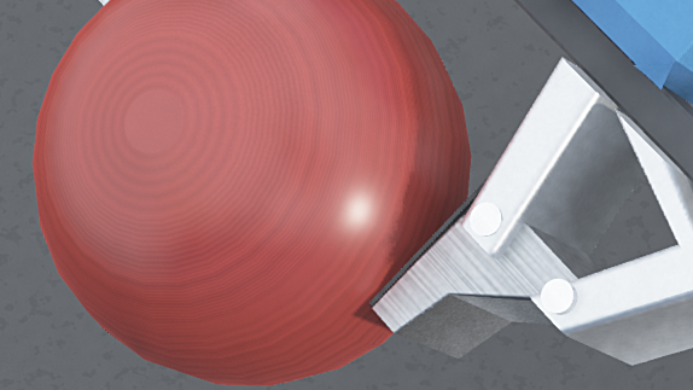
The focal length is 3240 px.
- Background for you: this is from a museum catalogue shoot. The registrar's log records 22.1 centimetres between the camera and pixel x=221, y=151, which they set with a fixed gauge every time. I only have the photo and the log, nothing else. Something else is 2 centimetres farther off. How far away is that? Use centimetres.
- 24.1 centimetres.
